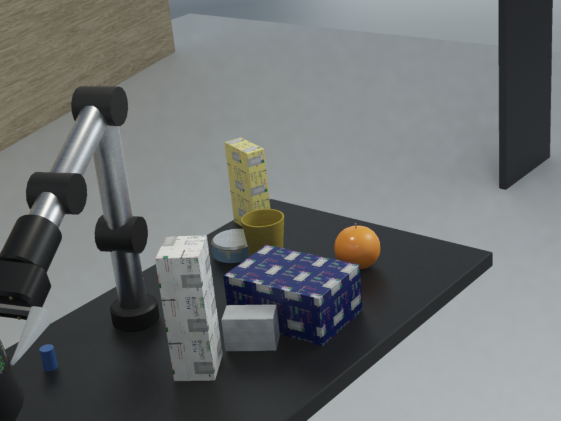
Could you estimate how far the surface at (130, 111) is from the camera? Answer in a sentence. It's roughly 5.79 m from the lens.
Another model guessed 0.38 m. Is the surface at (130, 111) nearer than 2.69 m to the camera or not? No.
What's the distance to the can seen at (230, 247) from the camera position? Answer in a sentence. It's roughly 1.84 m from the lens.
